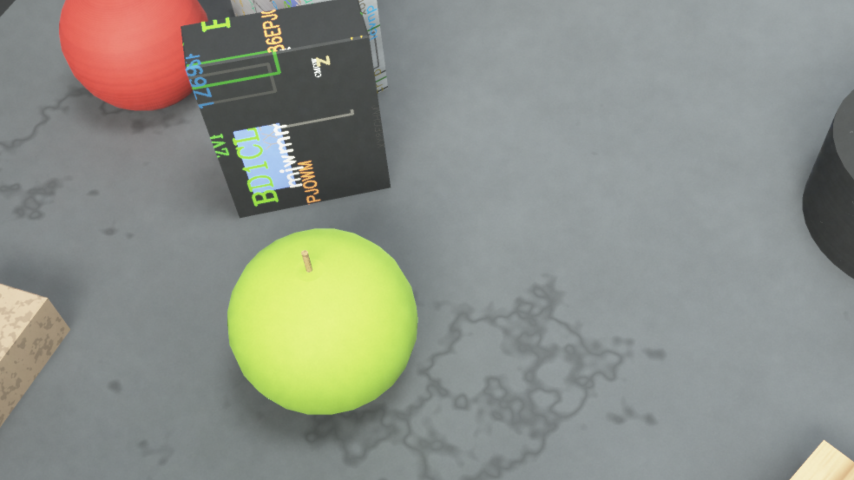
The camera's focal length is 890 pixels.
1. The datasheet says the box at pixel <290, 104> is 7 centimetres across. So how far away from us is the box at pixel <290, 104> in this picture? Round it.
The depth is 36 centimetres.
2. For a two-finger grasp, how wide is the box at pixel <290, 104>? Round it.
7 centimetres
